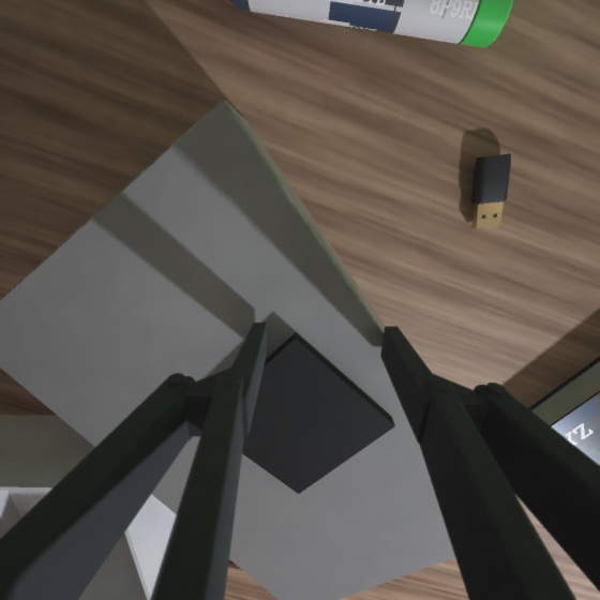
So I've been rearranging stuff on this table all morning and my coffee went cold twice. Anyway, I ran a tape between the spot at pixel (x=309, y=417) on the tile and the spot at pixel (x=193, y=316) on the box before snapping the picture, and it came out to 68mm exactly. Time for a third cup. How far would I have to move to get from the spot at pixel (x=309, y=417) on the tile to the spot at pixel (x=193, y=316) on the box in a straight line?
68mm
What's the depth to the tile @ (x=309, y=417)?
139mm
